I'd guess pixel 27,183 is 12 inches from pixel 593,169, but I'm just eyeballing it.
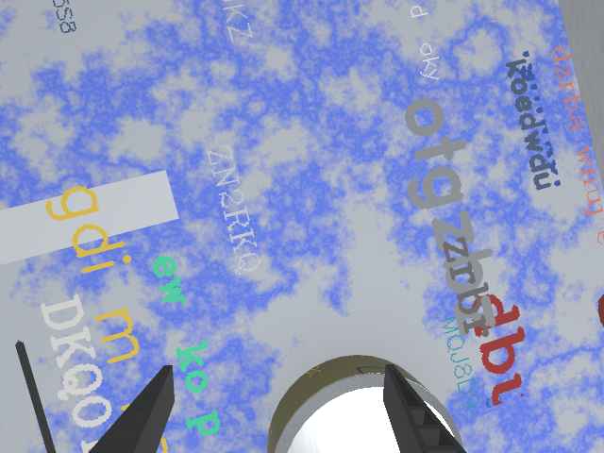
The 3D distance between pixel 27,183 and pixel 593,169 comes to 11 inches.
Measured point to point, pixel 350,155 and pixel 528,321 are 5 inches apart.
